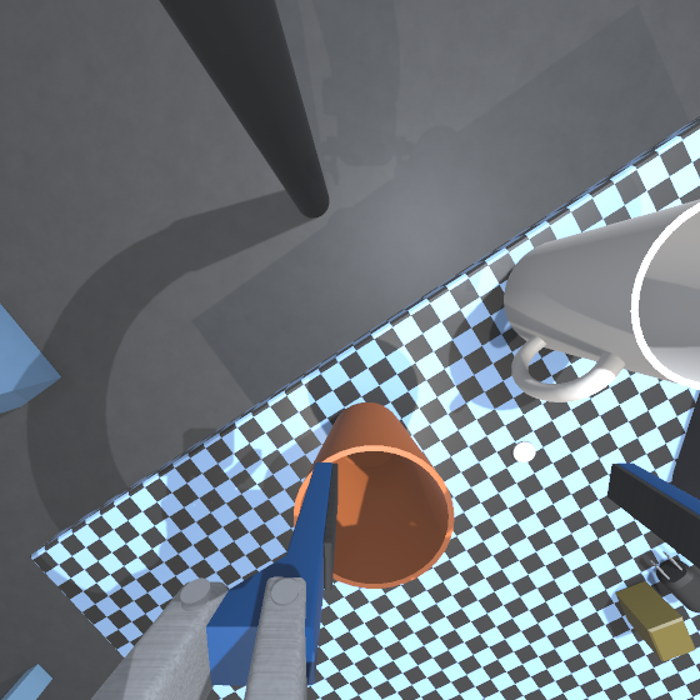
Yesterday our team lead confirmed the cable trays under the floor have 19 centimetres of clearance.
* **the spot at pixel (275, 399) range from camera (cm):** 25.5
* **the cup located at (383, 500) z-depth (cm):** 22.2
